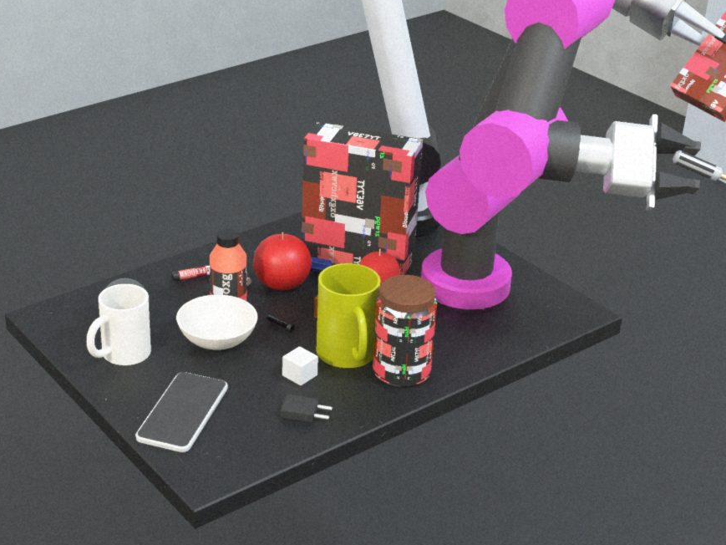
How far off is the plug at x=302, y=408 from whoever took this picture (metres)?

1.66

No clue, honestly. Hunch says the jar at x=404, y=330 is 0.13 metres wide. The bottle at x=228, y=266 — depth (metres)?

1.82

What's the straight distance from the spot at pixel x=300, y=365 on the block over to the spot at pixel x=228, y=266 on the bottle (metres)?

0.2

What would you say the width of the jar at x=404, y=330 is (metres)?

0.07

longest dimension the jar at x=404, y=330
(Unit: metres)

0.14

